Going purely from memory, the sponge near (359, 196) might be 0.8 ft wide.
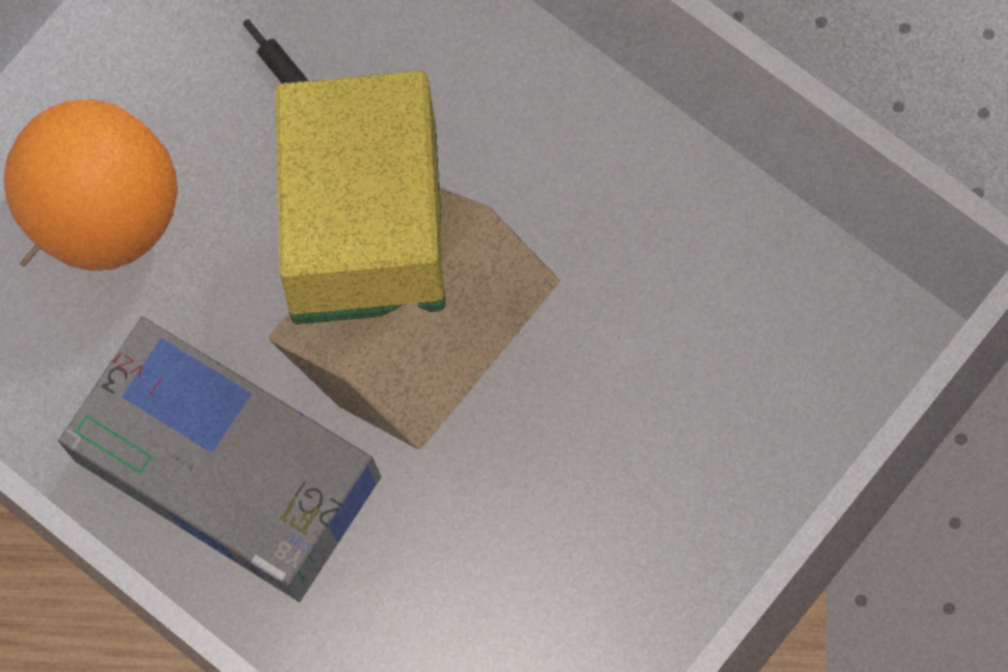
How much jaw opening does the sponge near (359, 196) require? 0.2 ft
